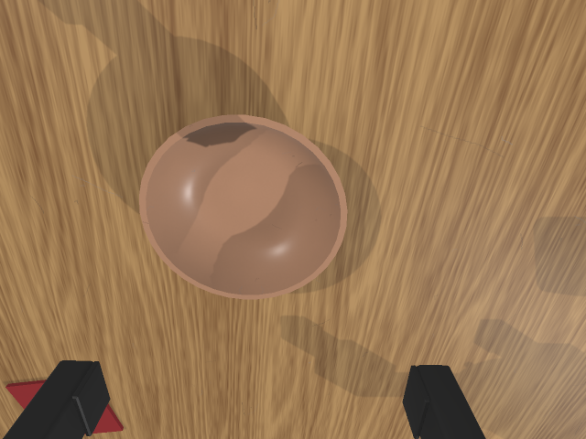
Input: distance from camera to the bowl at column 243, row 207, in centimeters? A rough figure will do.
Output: 18
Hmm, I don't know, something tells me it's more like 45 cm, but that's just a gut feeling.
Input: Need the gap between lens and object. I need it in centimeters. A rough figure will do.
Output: 18
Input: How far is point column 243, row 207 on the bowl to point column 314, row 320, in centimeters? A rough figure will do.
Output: 9
